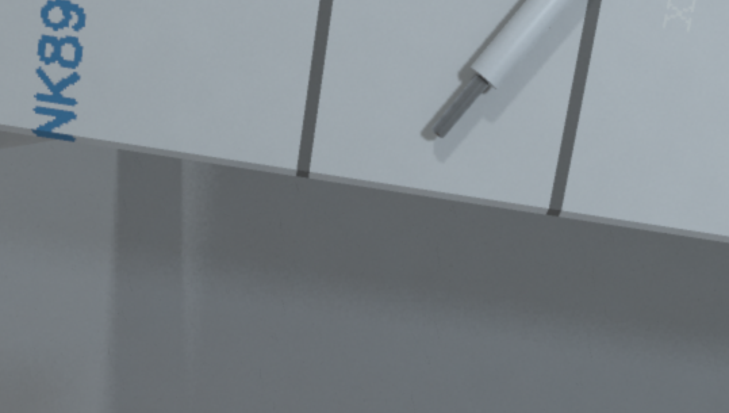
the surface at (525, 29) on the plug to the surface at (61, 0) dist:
0.116 meters.
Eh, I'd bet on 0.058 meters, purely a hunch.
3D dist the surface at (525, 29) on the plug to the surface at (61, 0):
0.116 meters.
